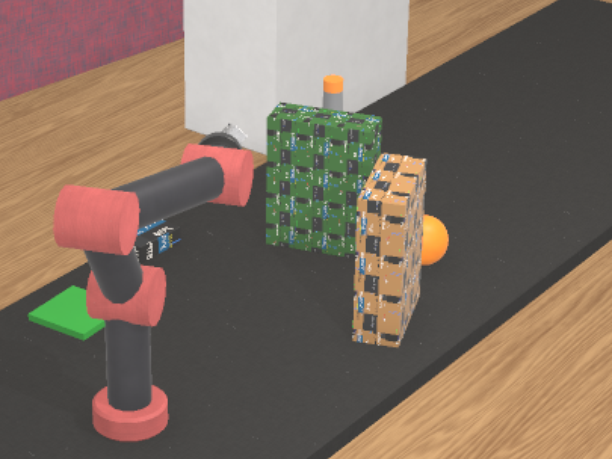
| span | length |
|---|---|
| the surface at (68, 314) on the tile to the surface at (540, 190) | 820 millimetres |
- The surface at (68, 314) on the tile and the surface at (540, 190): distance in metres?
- 0.82 m
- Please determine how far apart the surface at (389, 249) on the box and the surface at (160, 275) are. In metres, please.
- 0.35 m
